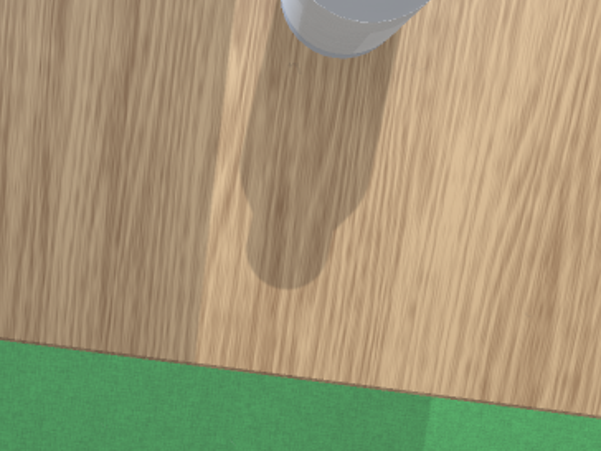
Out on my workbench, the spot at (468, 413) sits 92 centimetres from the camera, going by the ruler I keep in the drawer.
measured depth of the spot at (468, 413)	92 centimetres
